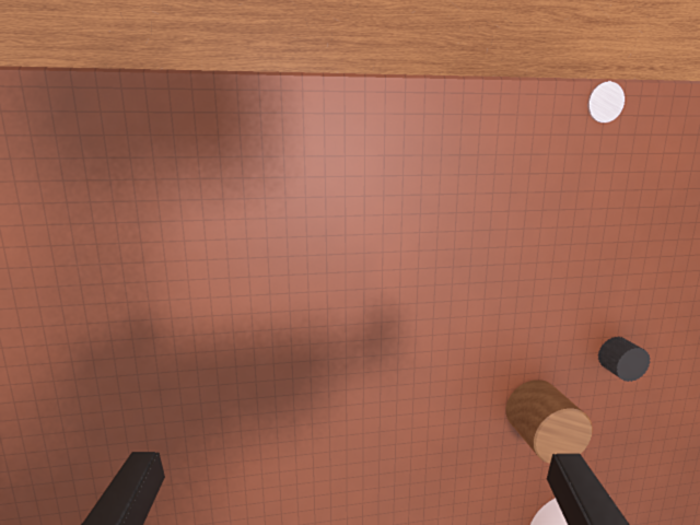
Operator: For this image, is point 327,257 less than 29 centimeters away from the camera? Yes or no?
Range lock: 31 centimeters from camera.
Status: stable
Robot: No
